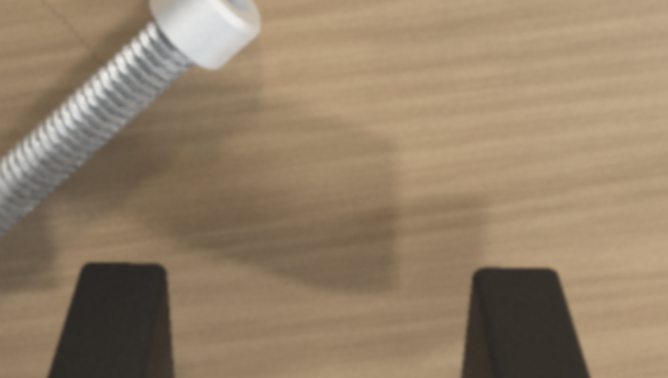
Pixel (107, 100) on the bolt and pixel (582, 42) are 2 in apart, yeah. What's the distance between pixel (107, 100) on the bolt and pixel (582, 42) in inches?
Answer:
2 in.
